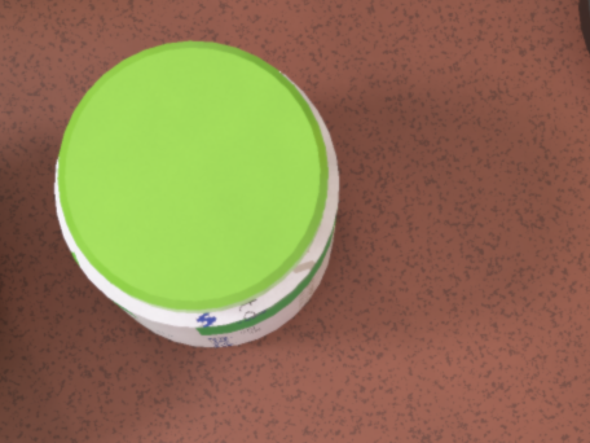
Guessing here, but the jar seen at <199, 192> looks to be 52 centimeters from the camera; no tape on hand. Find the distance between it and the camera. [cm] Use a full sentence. Along the camera's viewing axis, the jar seen at <199, 192> is 46.9 centimeters out.
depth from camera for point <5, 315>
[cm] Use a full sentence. Along the camera's viewing axis, point <5, 315> is 57.9 centimeters out.
